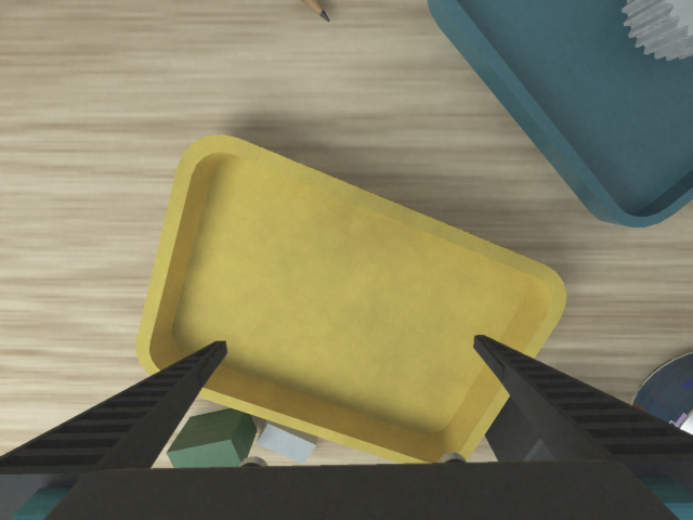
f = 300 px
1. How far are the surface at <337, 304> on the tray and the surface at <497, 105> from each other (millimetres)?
136
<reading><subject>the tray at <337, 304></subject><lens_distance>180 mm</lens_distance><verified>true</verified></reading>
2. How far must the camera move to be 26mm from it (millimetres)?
154
